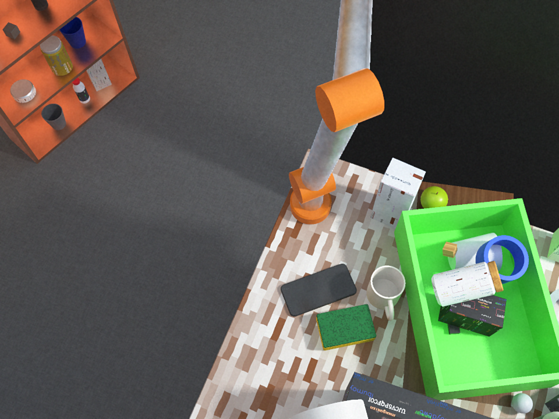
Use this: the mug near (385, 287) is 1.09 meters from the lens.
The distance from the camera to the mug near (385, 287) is 1.09 meters.
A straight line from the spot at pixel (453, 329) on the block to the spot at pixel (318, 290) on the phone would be 0.223 meters long.
